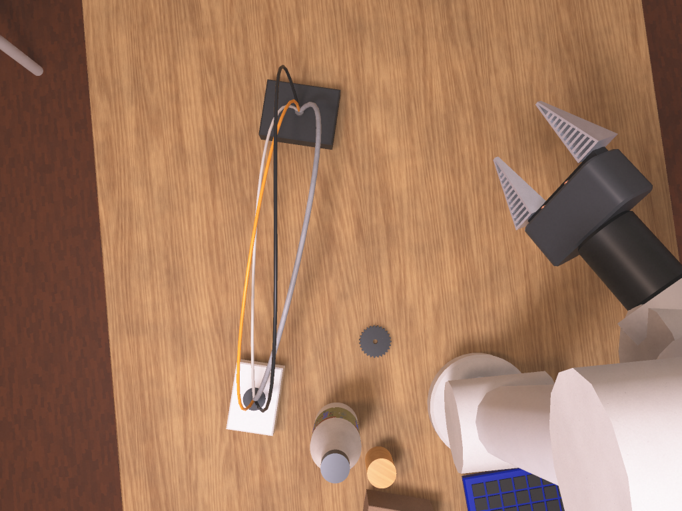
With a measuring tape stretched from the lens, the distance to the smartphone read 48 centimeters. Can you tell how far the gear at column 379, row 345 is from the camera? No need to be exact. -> 88 centimeters
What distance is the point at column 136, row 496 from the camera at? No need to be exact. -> 87 centimeters
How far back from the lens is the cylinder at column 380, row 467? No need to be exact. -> 81 centimeters
